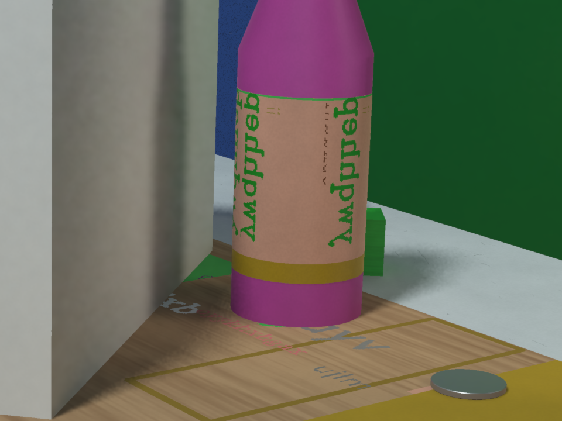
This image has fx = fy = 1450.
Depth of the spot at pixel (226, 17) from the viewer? 3468 millimetres
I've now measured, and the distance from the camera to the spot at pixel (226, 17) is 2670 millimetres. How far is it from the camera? 2670 millimetres
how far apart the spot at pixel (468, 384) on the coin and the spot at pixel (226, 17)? 2380 millimetres
